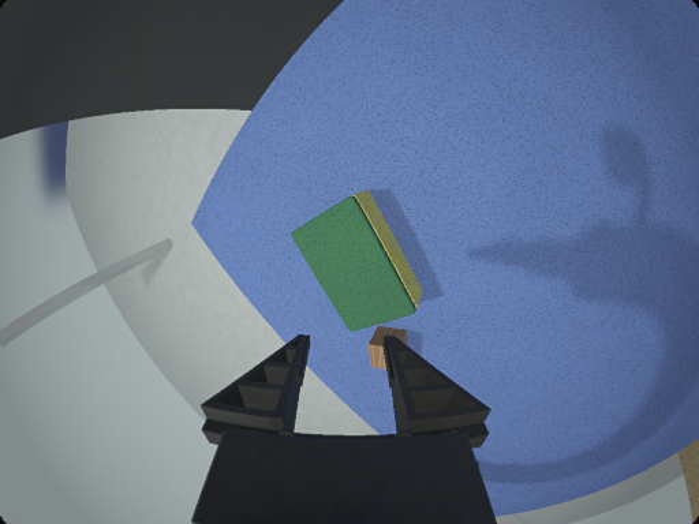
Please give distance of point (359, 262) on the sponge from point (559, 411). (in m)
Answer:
Somewhere around 0.321 metres.
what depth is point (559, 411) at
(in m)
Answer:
Somewhere near 0.23 metres.
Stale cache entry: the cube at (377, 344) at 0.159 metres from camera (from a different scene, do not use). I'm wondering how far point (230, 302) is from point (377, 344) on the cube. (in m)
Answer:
My estimate is 1.549 metres.
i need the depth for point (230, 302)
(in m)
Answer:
Point (230, 302) sits about 1.578 metres away.
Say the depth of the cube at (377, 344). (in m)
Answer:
Depth: 0.254 metres.
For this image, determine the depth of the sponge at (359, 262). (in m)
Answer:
Looks like 0.216 metres.
